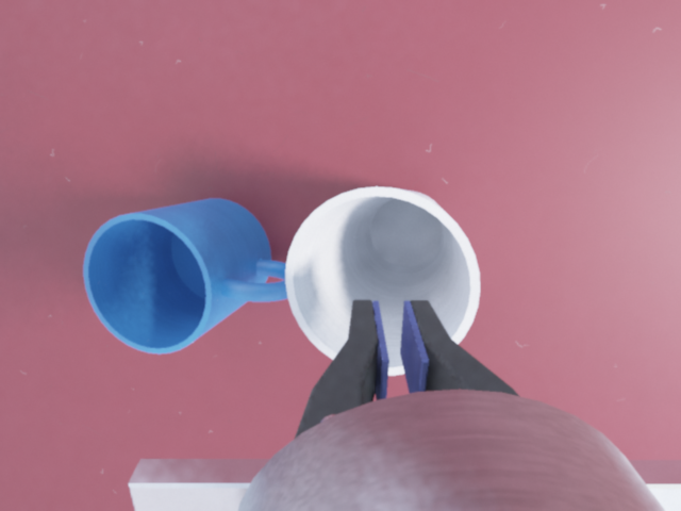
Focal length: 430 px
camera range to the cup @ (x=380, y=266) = 0.253 m
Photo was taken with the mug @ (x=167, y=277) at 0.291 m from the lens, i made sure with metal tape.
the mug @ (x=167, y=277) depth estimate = 0.291 m
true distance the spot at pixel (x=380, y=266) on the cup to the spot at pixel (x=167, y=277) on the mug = 0.145 m
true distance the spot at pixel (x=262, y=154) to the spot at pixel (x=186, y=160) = 0.054 m
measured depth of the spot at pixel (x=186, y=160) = 0.285 m
